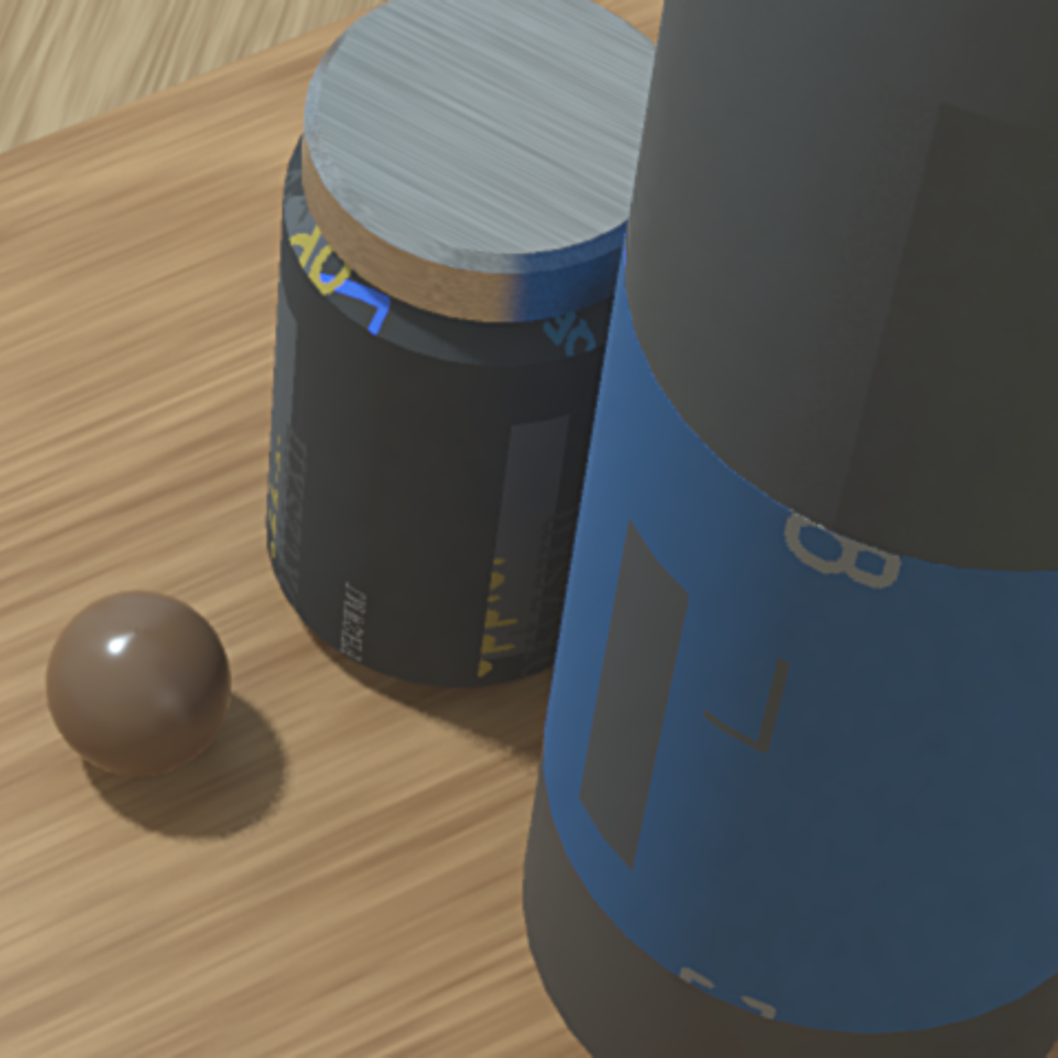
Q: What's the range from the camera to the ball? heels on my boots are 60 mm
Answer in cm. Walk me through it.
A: Physical span ~ 2.9 cm
Edges: (55, 724), (220, 641)
Span in the image = sqrt((220 - 55)**2 + (724 - 641)**2) = 185 px
Focal length ~ 3970 px
Distance from the camera = focal length * physical span / span in the image = 3970 * 2.9 / 185 = 62.2 cm
